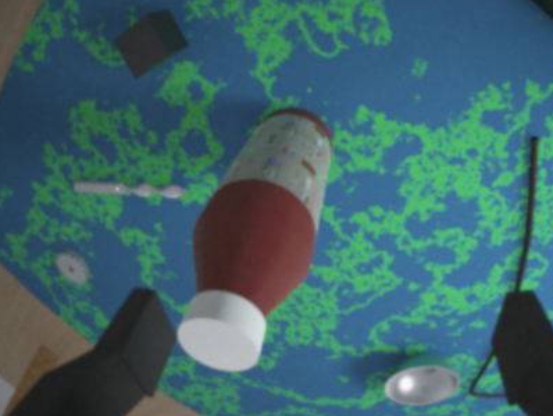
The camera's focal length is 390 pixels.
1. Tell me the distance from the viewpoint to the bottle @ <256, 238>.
approx. 5.9 in
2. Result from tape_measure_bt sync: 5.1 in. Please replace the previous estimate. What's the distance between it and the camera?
5.1 in
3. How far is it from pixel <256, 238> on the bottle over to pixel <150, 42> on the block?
approx. 5.2 in
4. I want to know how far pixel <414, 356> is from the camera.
approx. 12.2 in
